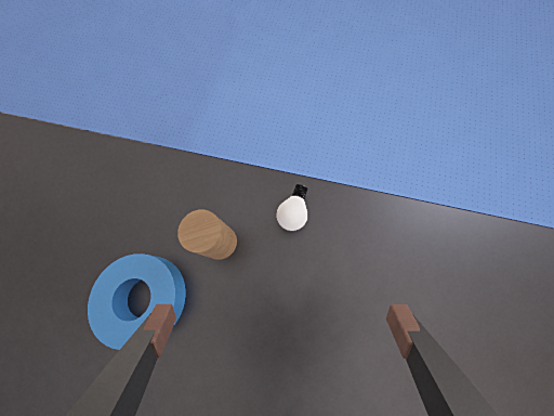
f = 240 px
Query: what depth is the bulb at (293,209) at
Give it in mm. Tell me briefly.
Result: The bulb at (293,209) sits about 199 millimeters away.
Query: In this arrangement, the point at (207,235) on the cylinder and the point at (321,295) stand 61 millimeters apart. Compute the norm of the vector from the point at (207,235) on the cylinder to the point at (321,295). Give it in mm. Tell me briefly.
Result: 61 millimeters
